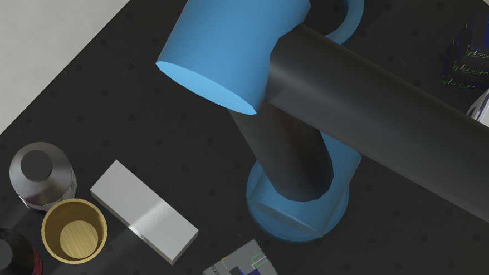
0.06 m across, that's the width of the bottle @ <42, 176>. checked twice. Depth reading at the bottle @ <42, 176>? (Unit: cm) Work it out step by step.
Actual size = 6.0 cm (given)
Edges: (16, 192), (68, 161)
Size in pixels = sqrt((68 - 16)**2 + (192 - 161)**2) = 61 px
Focal length ~ 1750 px
Distance = focal length * actual size / size in pixels = 1750 * 6.0 / 61 = 172.1 cm
